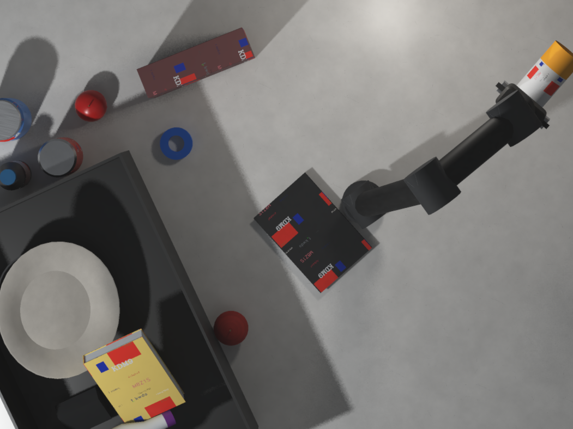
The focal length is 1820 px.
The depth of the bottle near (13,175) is 3.43 m.
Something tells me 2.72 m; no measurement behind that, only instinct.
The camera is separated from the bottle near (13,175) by 3.43 m.
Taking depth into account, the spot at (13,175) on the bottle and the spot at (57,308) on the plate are 0.26 m apart.
